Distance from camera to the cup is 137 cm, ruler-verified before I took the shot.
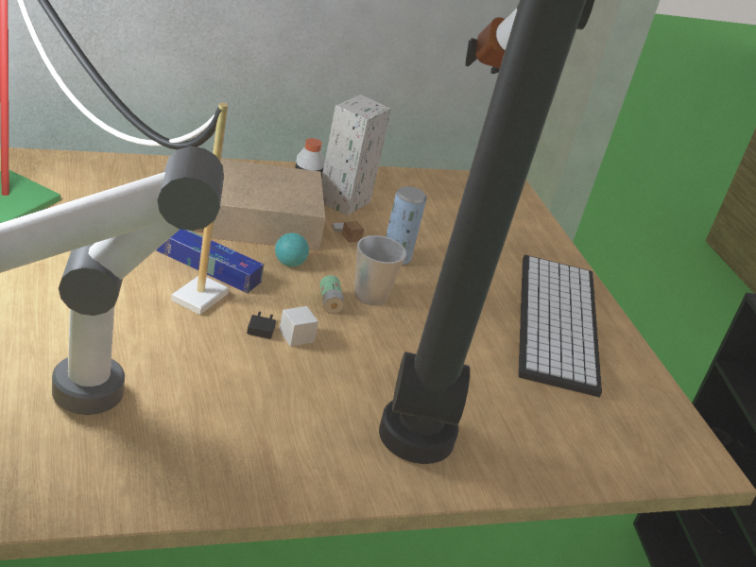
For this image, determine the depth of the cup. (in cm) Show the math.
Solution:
Depth = 137.0 cm (from the question)
There's nothing to calculate: the depth is 137.0 cm.
